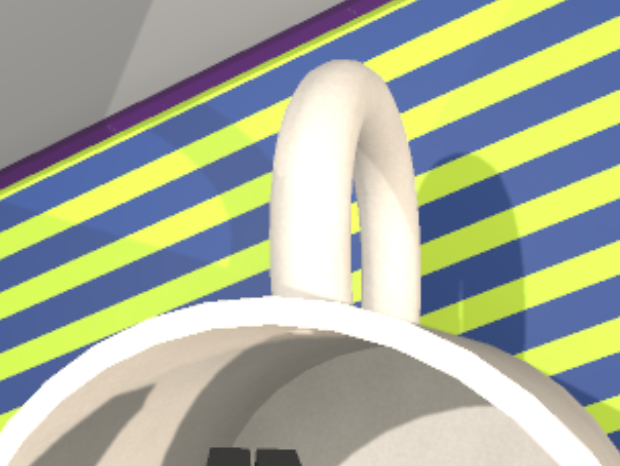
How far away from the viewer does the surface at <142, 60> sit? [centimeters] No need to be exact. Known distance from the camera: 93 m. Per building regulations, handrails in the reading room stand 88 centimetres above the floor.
I think there's been a mix-up: it looks like 93 centimetres, not 93 m.
